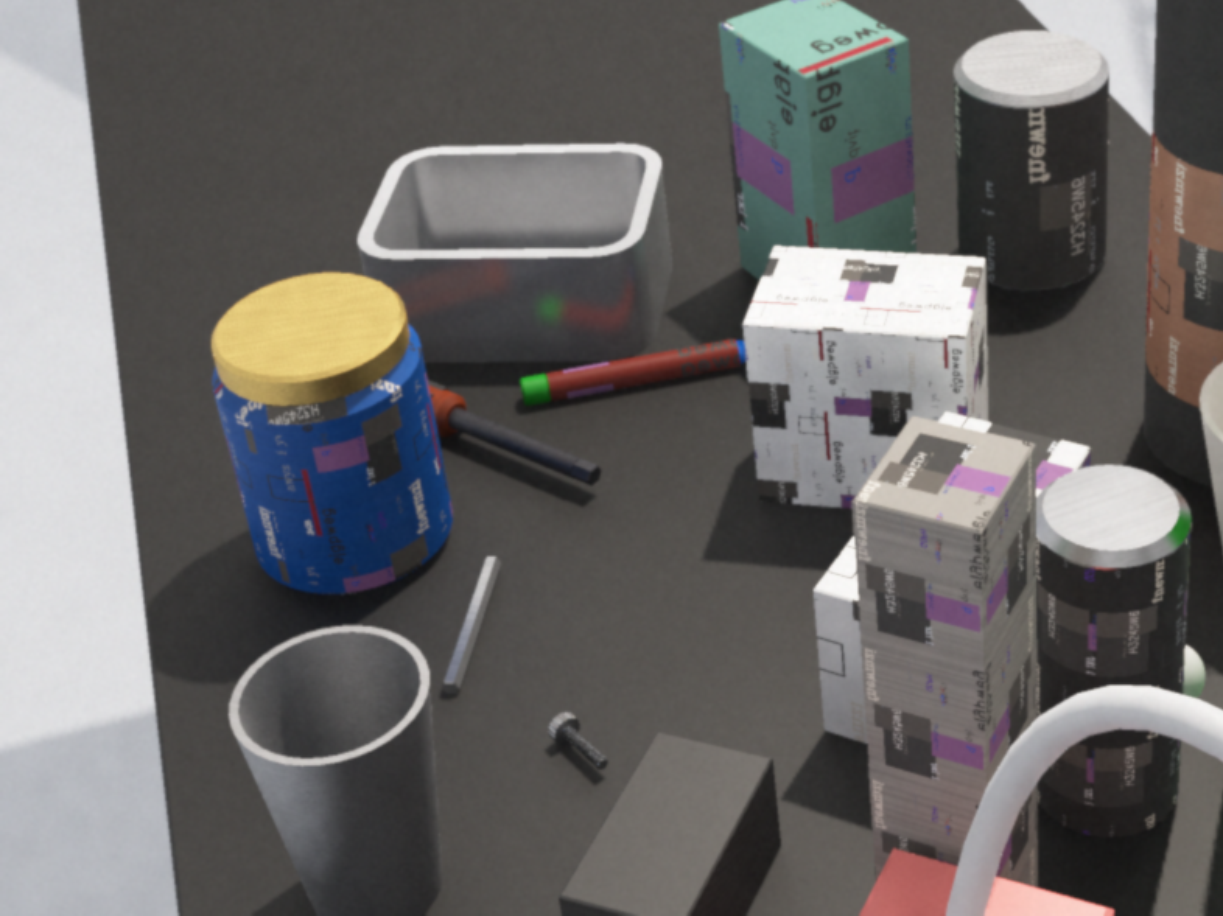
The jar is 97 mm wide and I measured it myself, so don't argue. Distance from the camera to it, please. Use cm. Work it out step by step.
True size ≈ 9.7 cm (as stated)
Endpoints: (231, 454), (432, 413)
Size in the image = √((432 - 231)² + (454 - 413)²) = 205 px
Focal length ≈ 2200 px
Distance from the camera = focal length · true size / size in the image = 2200 · 9.7 / 205 = 104.1 cm
